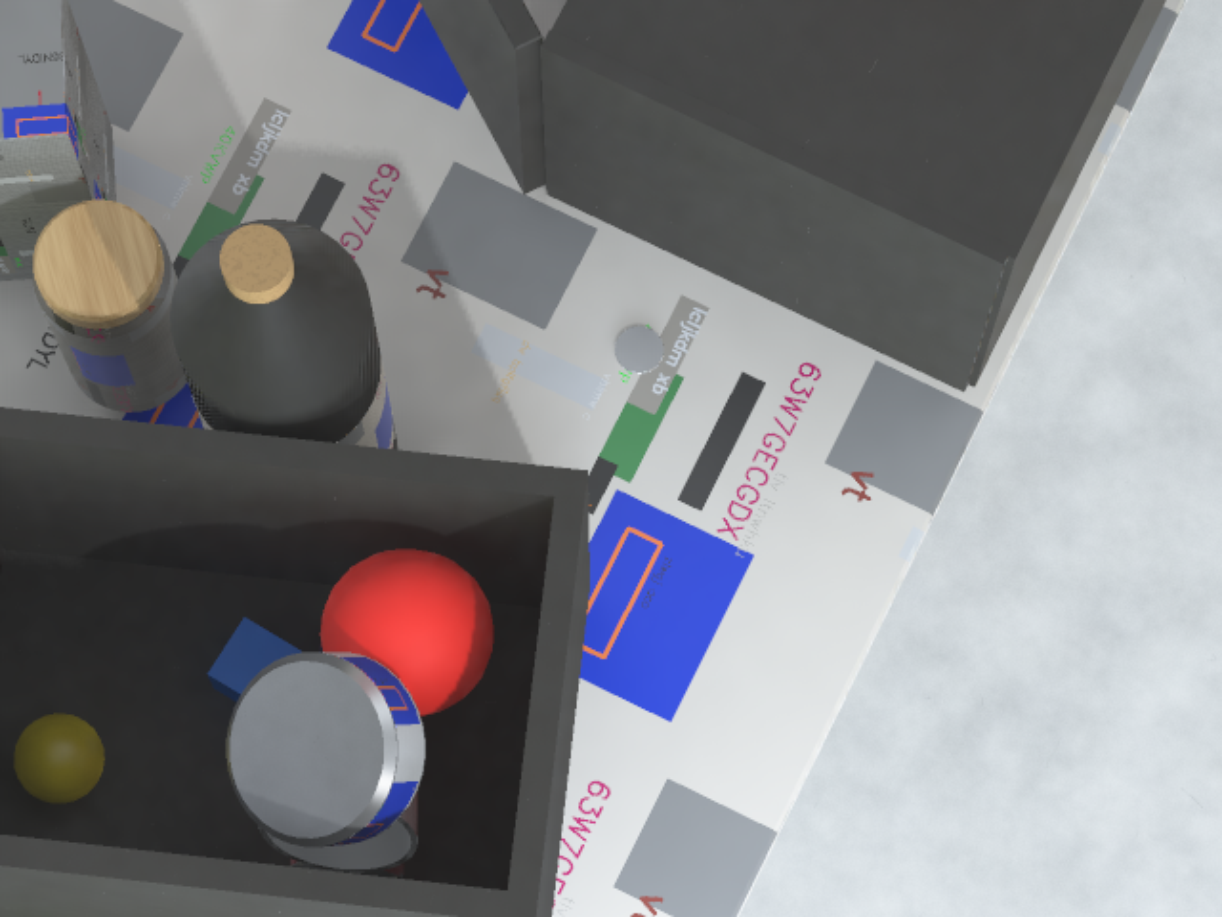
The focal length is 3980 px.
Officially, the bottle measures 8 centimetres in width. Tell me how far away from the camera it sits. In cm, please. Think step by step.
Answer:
True span = 8.0 cm (given)
Opposite edges: (180, 361), (375, 325)
Span in the image = sqrt((375 - 180)^2 + (361 - 325)^2) = 198 px
Depth = focal length * true span / span in the image = 3980 * 8.0 / 198 = 160.8 cm
